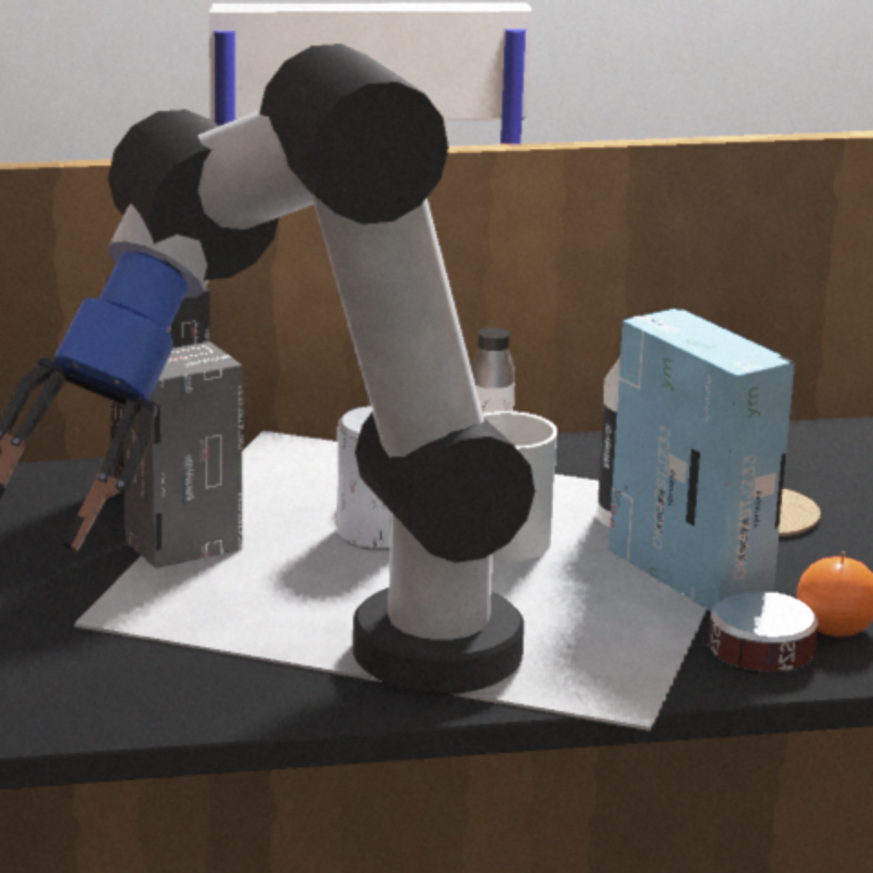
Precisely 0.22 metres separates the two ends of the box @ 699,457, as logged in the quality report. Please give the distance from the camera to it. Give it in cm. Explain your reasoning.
Real size = 22.0 cm (your figure)
Edge pixels: (691, 599), (709, 323)
Apparent size = √((709 − 691)² + (599 − 323)²) = 277 px
Focal length ≈ 2500 px
Depth = focal length × real size ÷ apparent size = 2500 × 22.0 ÷ 277 = 198.6 cm
